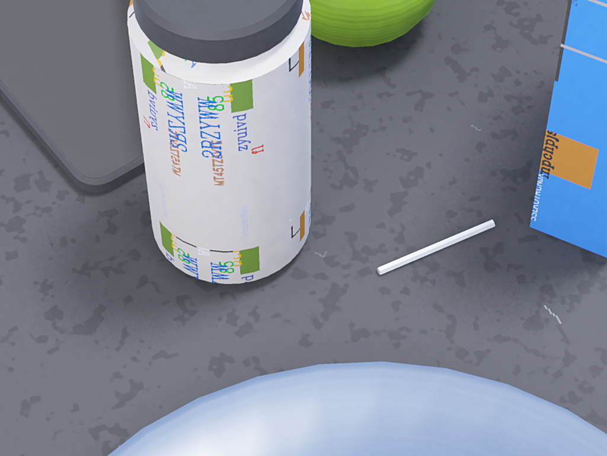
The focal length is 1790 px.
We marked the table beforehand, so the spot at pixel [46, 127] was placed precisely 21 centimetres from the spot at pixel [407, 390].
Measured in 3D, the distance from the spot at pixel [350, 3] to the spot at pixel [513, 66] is 9.1 centimetres.
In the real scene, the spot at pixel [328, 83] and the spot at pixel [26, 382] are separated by 20.2 centimetres, point to point.
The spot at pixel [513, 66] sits 82.6 centimetres from the camera.
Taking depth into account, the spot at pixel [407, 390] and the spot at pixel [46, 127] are 21 centimetres apart.
